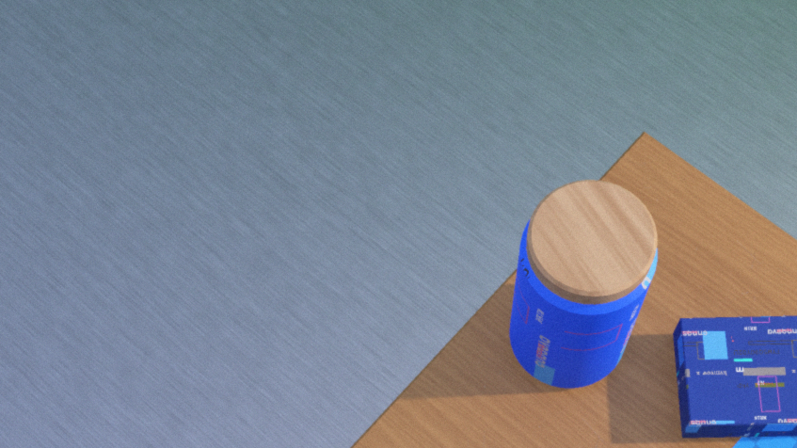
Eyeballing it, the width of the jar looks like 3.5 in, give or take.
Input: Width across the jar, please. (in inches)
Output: 2.8
